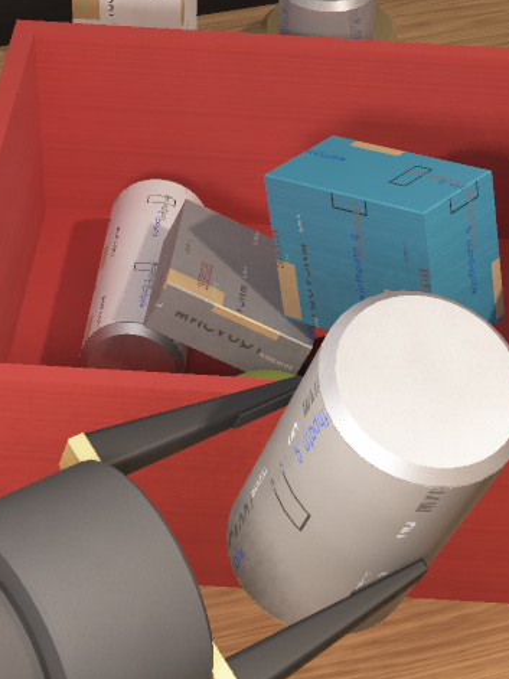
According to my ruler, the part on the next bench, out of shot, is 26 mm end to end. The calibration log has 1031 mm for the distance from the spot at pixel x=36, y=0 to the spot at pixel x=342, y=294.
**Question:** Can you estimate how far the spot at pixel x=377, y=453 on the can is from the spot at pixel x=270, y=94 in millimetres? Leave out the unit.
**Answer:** 849

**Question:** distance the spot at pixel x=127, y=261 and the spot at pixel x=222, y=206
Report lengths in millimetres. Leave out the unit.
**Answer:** 175

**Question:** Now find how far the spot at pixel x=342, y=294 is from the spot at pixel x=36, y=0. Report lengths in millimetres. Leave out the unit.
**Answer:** 1031

